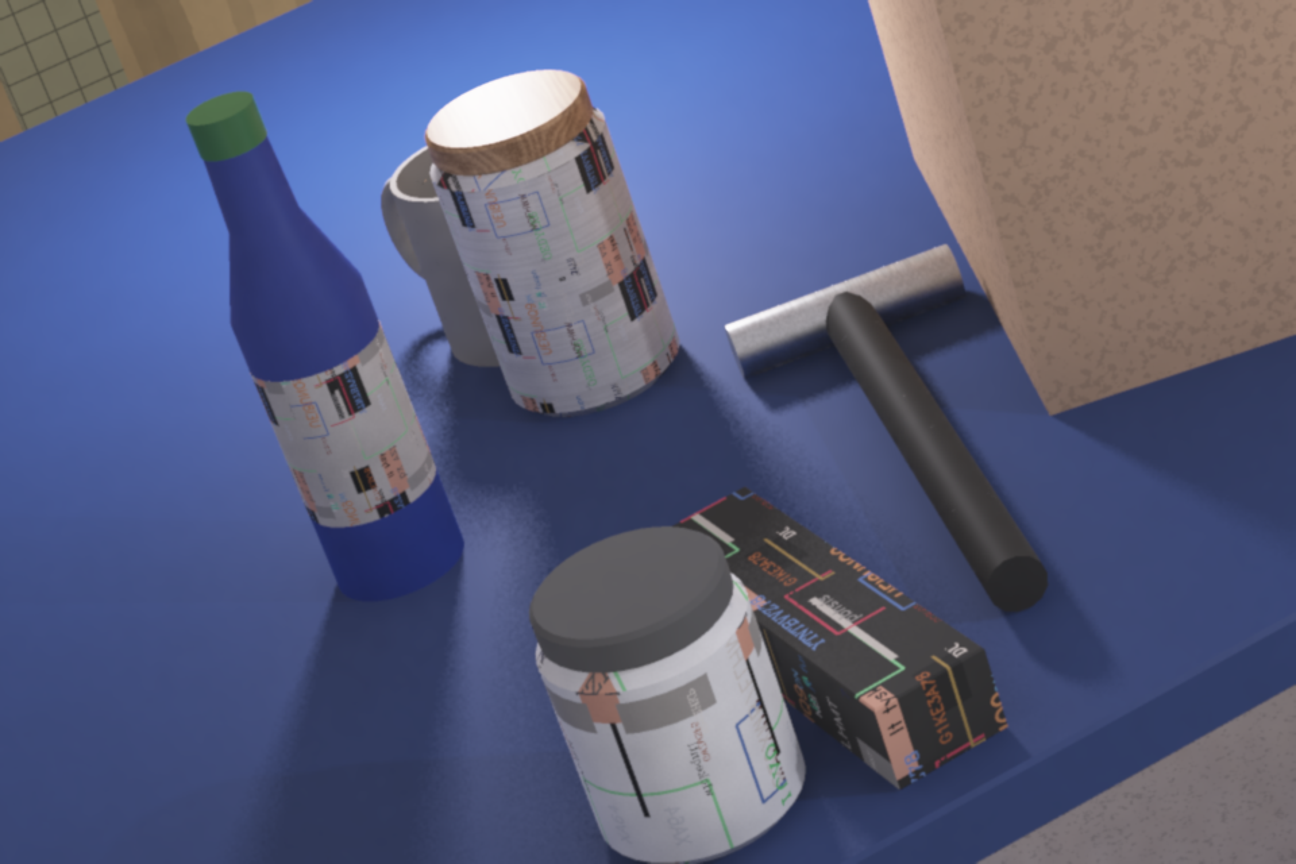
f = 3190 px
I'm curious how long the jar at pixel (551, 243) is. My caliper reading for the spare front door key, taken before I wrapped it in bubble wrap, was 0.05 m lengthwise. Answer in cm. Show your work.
Distance ≈ 149.3 cm
Edges: (494, 81), (606, 408)
Size in the image = sqrt((606 - 494)^2 + (408 - 81)^2) = 346 px
Real size = distance * size in the image / focal length = 149.3 * 346 / 3190 = 16.2 cm
